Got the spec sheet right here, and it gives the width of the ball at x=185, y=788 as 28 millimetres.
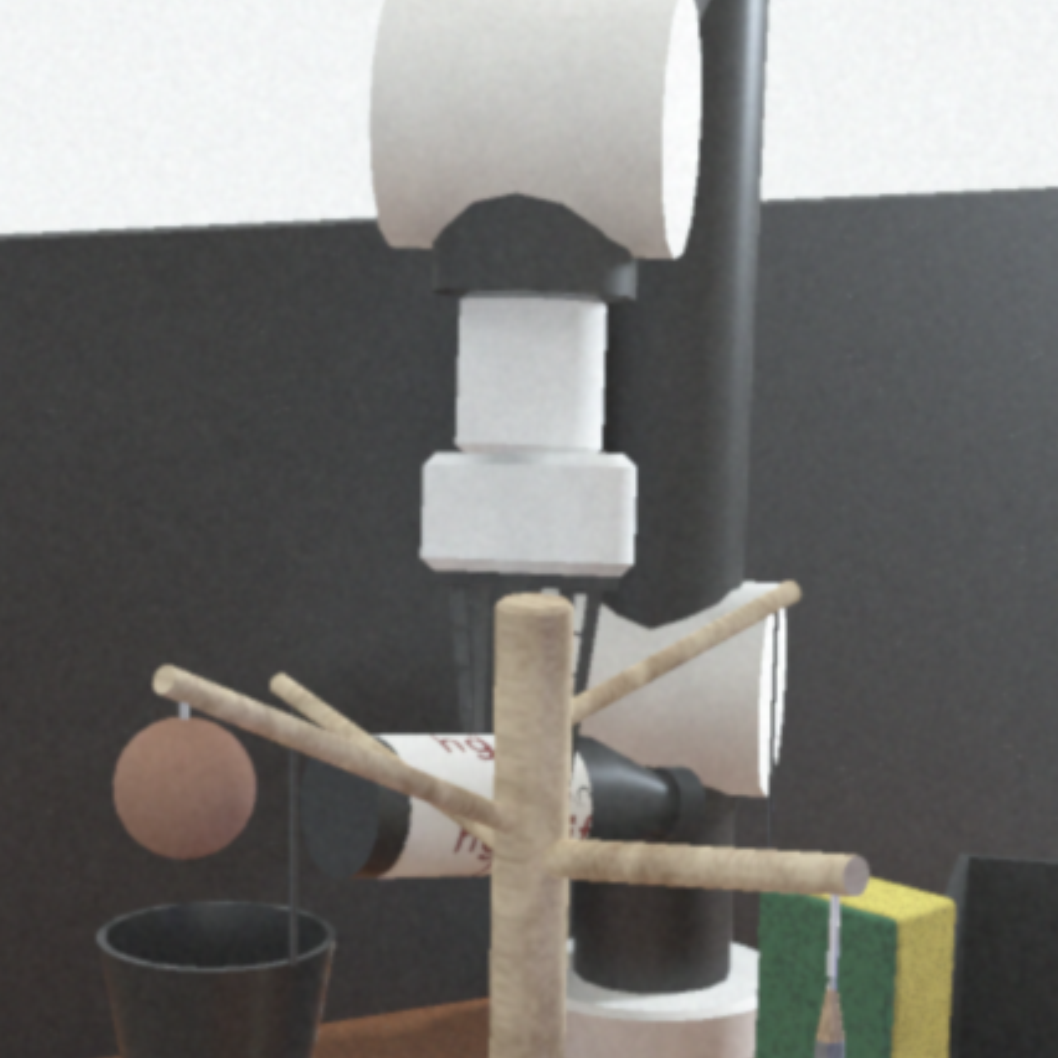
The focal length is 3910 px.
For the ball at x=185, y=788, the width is 28 millimetres.
